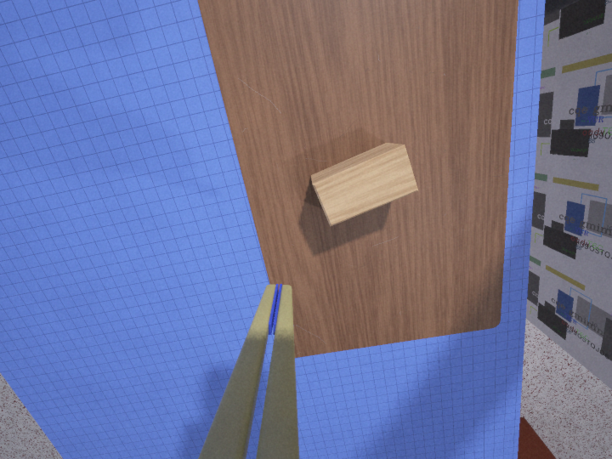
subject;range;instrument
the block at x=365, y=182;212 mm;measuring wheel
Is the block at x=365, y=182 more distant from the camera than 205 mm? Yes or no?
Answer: Yes.
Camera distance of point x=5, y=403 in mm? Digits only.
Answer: 1487
